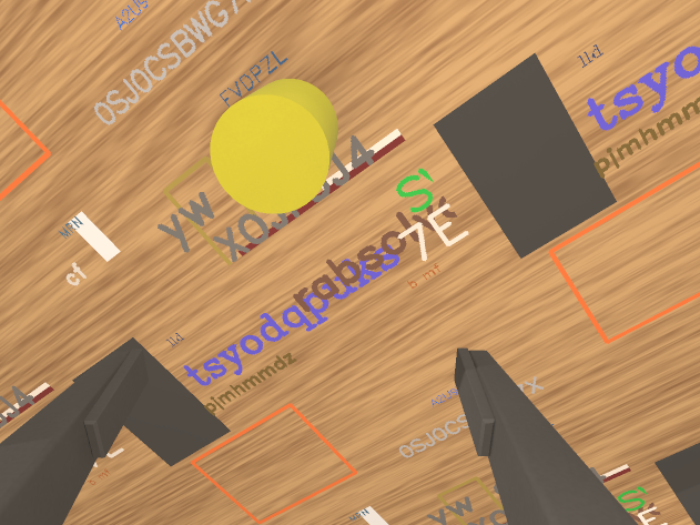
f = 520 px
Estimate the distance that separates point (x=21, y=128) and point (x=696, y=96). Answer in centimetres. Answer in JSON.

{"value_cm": 26.7}

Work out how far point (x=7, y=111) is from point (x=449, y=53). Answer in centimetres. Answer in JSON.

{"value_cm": 17.7}

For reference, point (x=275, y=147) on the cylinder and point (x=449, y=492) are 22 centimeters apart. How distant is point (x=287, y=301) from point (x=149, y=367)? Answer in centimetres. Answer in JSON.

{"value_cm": 8.1}

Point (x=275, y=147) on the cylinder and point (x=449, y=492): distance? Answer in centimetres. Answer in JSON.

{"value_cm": 22}

